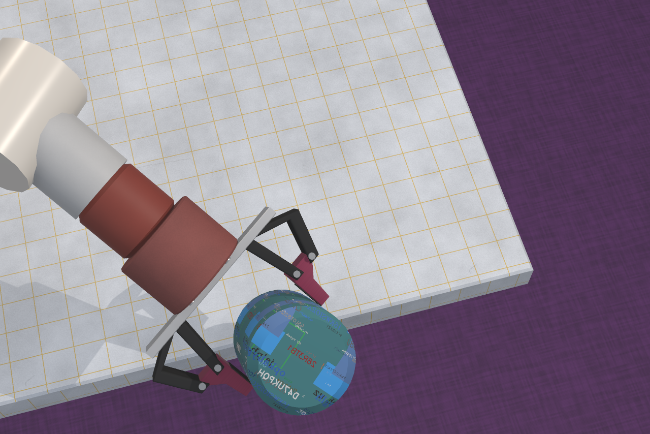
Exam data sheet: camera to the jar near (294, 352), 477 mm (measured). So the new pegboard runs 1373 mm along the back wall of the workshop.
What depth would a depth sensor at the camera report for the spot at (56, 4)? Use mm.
~715 mm.
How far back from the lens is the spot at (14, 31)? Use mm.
~704 mm.
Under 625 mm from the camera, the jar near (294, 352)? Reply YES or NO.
YES.
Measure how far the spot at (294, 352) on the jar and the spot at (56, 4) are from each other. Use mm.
~364 mm.
